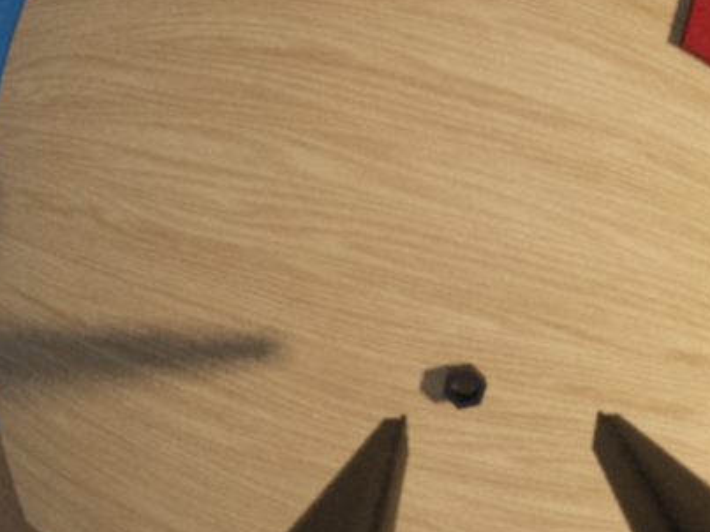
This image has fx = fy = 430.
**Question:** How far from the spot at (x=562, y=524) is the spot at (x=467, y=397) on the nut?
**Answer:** 0.09m

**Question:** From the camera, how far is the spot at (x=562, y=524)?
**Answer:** 0.17m

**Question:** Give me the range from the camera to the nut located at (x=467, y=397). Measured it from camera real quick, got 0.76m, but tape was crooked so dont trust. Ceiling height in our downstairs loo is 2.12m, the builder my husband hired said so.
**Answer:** 0.17m

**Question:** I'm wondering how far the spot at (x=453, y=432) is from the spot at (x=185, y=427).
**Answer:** 0.14m

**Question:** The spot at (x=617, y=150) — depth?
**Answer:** 0.14m

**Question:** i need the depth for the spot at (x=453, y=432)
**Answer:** 0.17m

